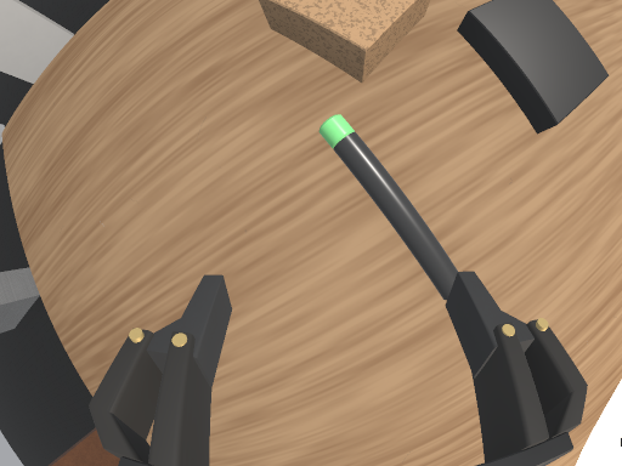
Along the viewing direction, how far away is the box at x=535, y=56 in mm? 108 mm.
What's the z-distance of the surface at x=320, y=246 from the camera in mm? 148 mm.
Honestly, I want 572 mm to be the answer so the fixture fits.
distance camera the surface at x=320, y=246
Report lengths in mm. 148 mm.
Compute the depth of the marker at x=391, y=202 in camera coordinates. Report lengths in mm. 130 mm.
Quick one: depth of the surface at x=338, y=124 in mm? 131 mm.
